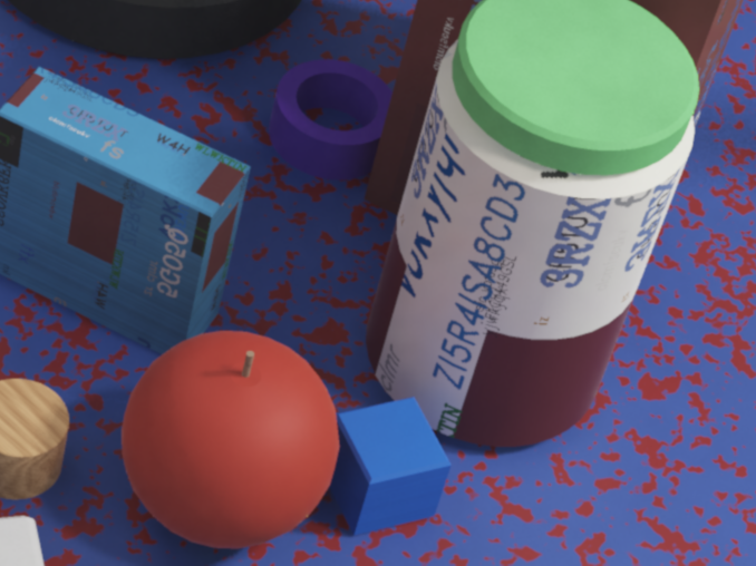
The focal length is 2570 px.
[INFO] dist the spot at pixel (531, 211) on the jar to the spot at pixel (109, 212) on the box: 15 cm.
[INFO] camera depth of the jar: 81 cm.
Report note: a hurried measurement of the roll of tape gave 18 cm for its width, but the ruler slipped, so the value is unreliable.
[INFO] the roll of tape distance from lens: 97 cm.
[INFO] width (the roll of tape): 4 cm.
